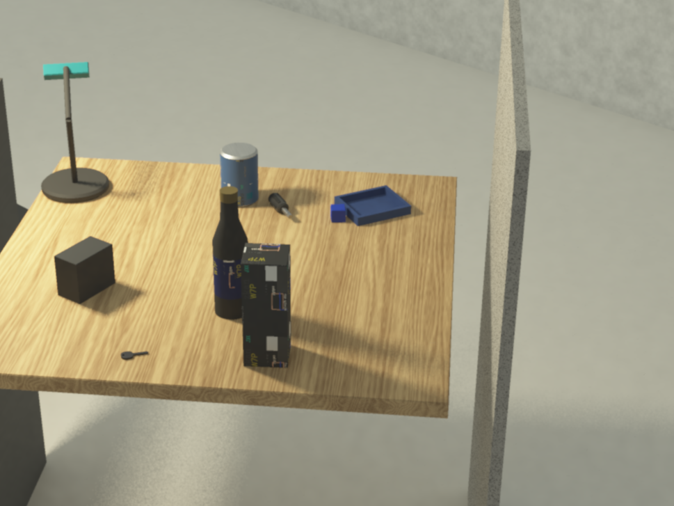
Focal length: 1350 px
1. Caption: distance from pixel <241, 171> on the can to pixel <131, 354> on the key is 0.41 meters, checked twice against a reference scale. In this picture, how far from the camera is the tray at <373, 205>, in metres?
approx. 1.97 meters
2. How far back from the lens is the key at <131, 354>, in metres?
approx. 1.62 meters
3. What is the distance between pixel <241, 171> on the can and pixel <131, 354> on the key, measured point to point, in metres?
0.41 meters
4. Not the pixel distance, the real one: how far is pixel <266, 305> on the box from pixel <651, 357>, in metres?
approx. 1.4 meters
